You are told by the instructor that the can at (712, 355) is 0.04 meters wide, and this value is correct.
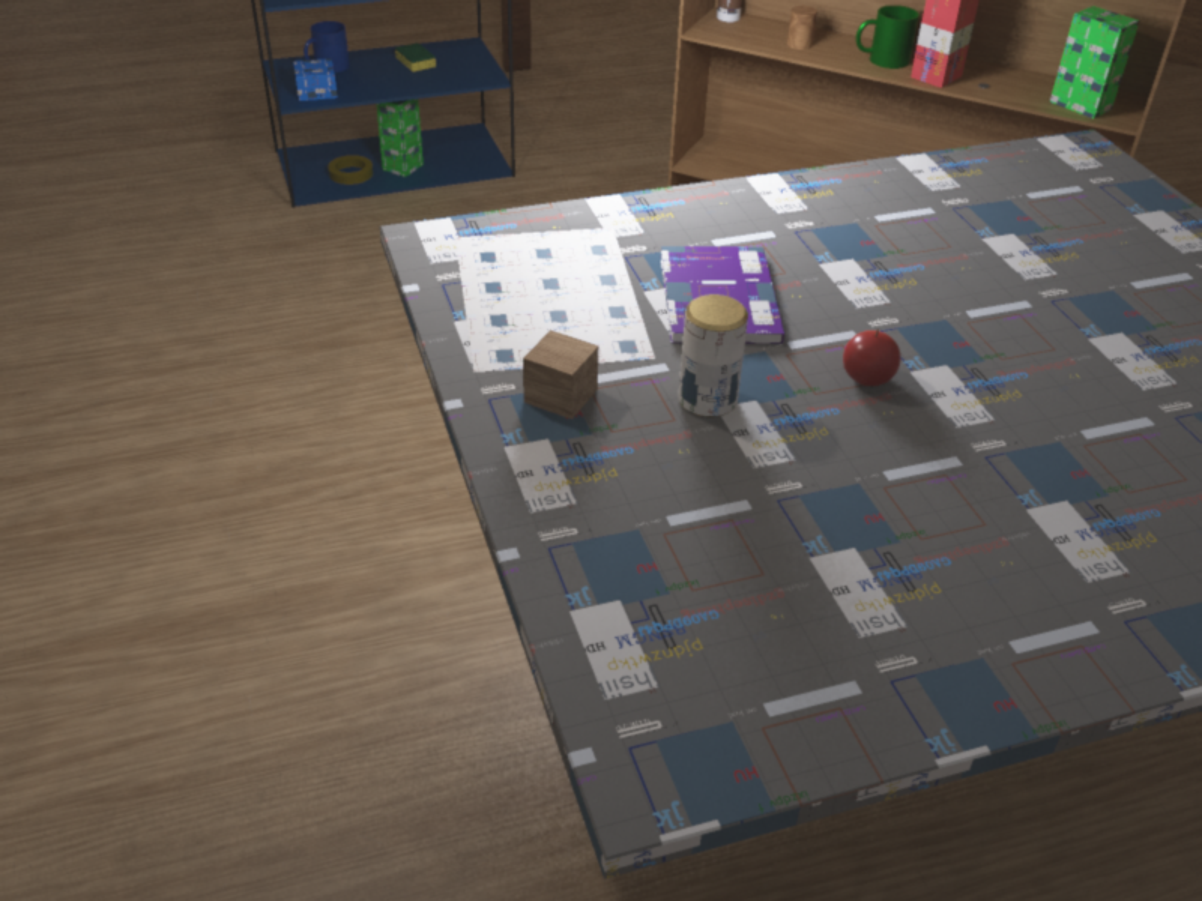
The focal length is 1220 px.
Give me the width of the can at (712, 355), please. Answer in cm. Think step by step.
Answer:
Physical span ≈ 4.0 cm, as given
No estimate is needed, so the answer is 4.0 cm.
